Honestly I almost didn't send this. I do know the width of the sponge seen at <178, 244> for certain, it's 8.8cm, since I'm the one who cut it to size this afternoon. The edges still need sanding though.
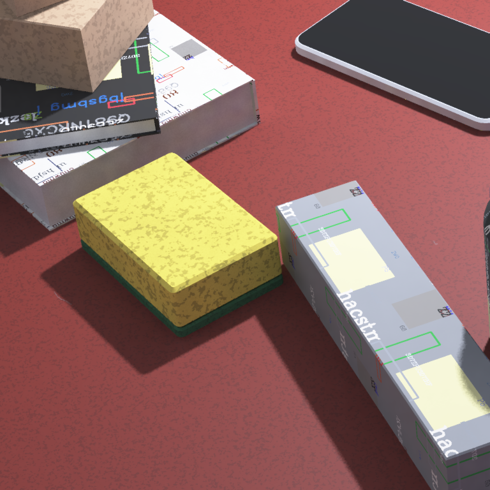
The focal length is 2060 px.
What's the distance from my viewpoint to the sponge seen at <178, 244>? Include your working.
Actual size = 8.8 cm (given)
Endpoints: (131, 293), (223, 193)
Apparent size = sqrt((223 - 131)^2 + (293 - 193)^2) = 136 px
Distance from the camera = focal length * actual size / apparent size = 2060 * 8.8 / 136 = 133.3 cm
